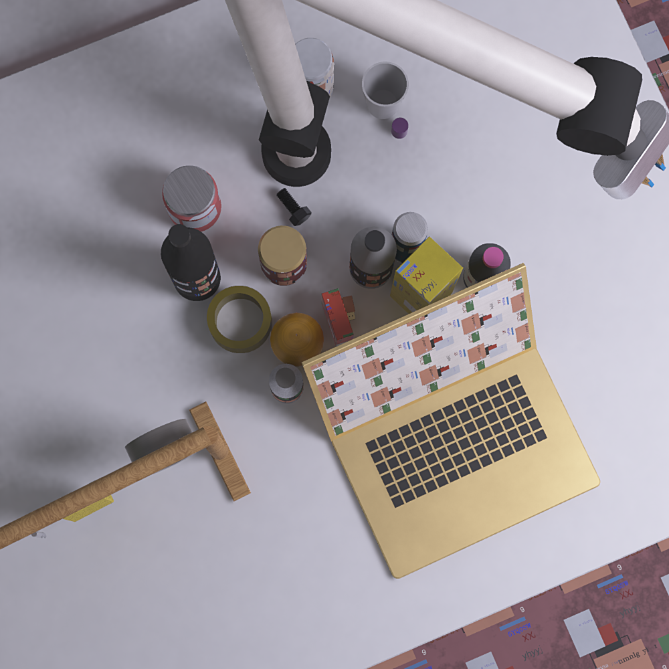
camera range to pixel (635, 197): 2.42 m
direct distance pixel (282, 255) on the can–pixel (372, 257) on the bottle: 0.15 m
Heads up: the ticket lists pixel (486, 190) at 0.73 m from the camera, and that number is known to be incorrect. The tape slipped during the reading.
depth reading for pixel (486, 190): 2.42 m
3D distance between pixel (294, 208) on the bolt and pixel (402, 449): 0.42 m
